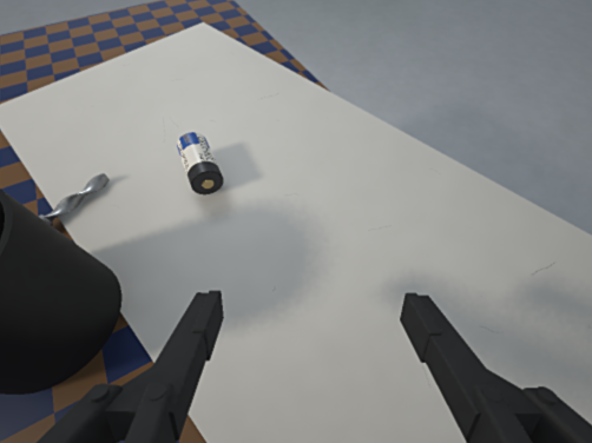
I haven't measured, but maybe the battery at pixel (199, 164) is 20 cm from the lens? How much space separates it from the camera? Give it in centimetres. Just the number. 22.2
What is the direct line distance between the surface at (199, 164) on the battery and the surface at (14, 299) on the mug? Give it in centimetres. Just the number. 13.6
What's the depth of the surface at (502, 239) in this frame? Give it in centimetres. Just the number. 21.1
